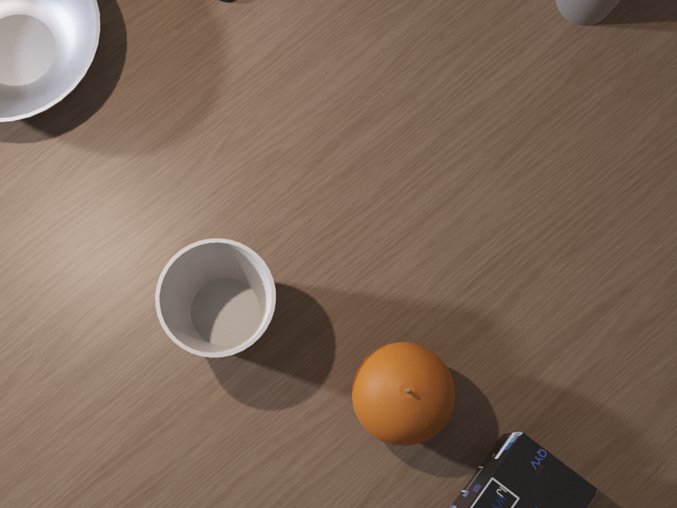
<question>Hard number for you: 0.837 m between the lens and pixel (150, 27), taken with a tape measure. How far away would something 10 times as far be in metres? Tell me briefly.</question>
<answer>That comes to 8.37 m.</answer>
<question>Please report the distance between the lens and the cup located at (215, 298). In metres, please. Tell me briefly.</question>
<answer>The camera is 0.788 m from the cup located at (215, 298).</answer>
